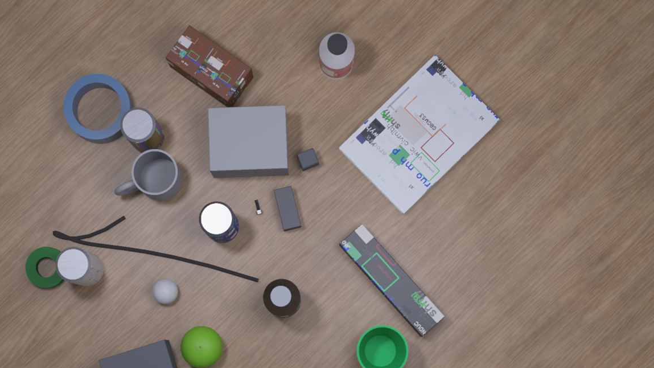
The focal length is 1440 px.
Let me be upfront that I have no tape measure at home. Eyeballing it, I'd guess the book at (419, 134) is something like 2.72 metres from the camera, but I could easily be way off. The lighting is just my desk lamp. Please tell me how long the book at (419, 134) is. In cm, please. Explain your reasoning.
Distance from the camera: about 227.3 cm
Edges: (370, 181), (467, 87)
Apparent span = sqrt((467 - 370)^2 + (181 - 87)^2) = 135 px
True span = distance from the camera * apparent span / focal length = 227.3 * 135 / 1440 = 21.3 cm
